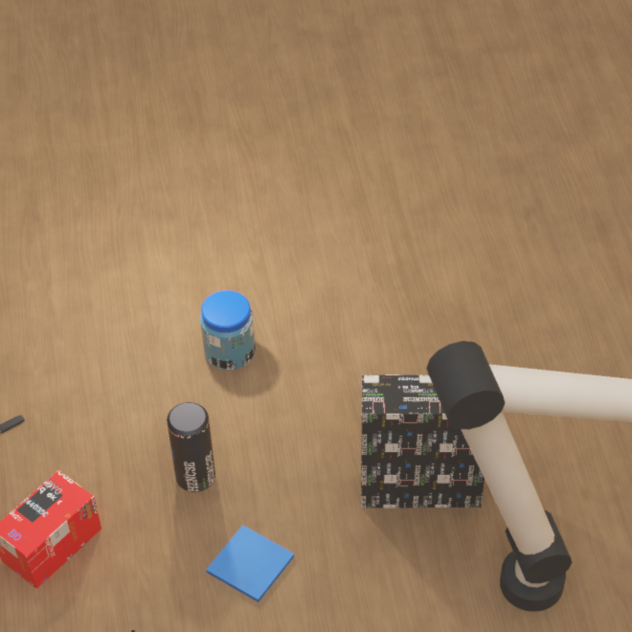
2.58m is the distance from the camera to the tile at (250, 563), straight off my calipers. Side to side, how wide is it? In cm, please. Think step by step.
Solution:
Distance ≈ 258.0 cm (given)
Endpoints: (224, 548), (276, 578)
Size in the image = √((276 − 224)² + (578 − 548)²) = 60 px
Focal length ≈ 1560 px
Real size = distance × size in the image / focal length = 258.0 × 60 / 1560 = 9.9 cm
